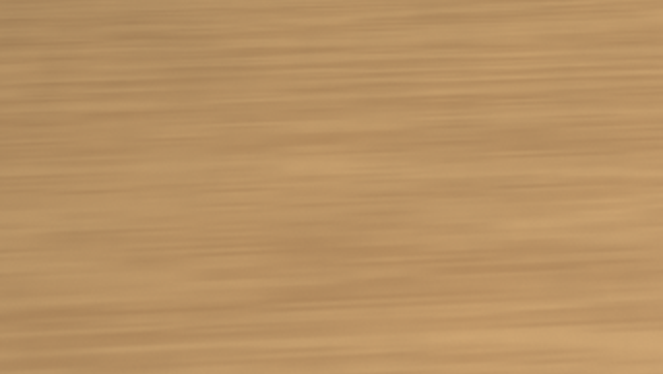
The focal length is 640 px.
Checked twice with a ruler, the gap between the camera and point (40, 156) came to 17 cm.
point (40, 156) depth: 17 cm
